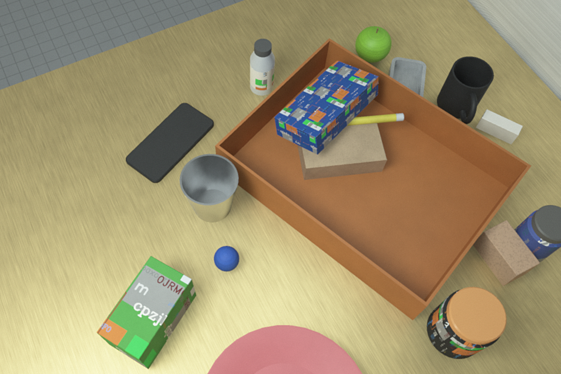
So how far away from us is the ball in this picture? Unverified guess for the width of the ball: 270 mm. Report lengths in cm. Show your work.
Real size ~ 3.8 cm
Opposite edges: (214, 258), (239, 258)
Size in the image = 239 - 214 = 25 px
Focal length ~ 550 px
Distance from the camera = focal length * real size / size in the image = 550 * 3.8 / 25 = 83.6 cm
